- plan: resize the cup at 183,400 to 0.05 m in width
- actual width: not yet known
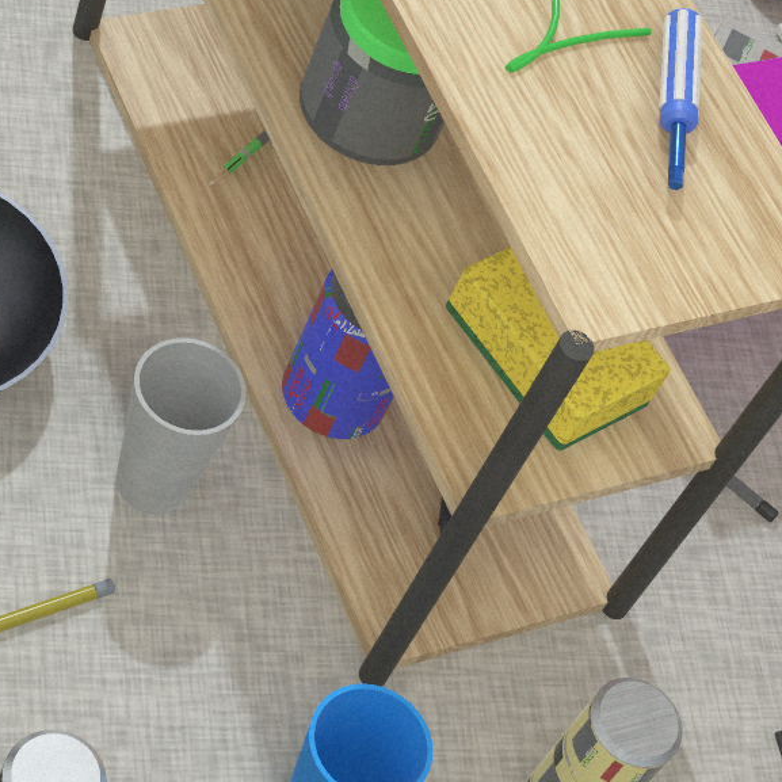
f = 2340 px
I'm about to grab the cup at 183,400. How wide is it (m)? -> 0.06 m.
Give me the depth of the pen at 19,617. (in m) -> 1.36 m.
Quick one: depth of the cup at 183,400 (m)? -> 1.41 m.
